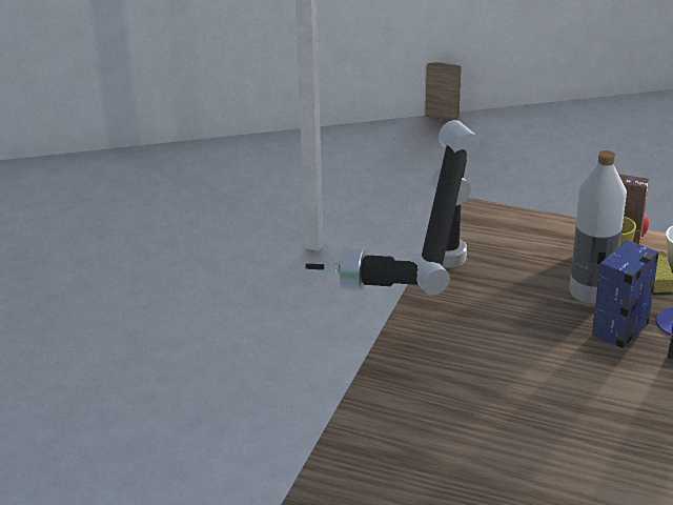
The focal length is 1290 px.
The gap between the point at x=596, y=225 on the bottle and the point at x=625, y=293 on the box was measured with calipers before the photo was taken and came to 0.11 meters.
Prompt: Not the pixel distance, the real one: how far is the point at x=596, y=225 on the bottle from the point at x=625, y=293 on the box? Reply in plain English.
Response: 0.11 meters

